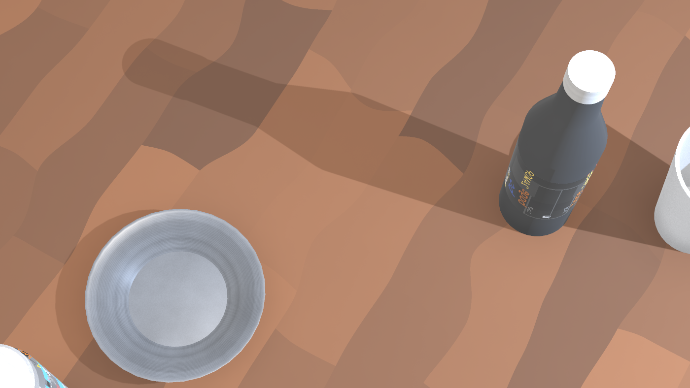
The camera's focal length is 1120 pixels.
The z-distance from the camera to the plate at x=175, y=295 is 0.888 metres.
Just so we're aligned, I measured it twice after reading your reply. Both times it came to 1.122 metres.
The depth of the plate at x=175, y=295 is 1.122 metres.
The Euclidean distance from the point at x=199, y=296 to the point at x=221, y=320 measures 0.034 metres.
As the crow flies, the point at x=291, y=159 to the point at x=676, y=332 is 0.43 metres.
